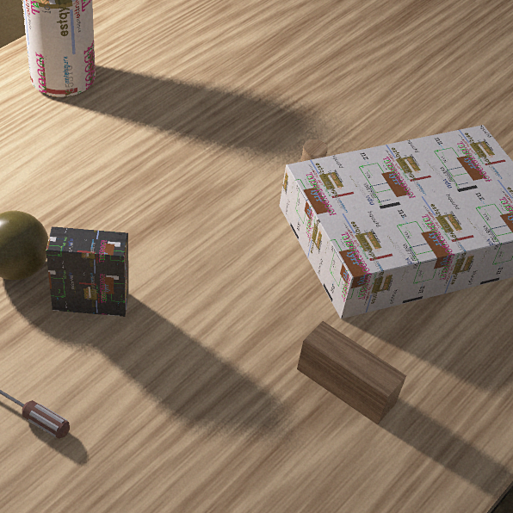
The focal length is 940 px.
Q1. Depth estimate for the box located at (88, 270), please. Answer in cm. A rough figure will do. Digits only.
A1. 84

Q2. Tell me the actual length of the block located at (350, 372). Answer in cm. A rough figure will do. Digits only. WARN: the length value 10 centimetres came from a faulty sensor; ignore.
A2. 9

